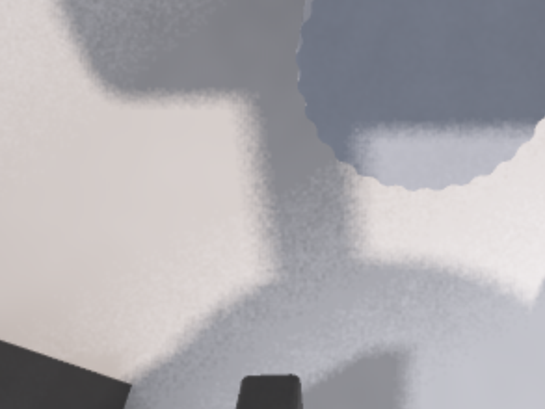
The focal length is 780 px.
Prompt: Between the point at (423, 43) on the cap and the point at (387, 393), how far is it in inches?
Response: About 3 inches.

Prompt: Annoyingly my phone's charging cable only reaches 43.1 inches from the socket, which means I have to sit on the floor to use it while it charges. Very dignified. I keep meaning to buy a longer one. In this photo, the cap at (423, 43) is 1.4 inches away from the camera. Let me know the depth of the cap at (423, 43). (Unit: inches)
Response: 1.4 inches.

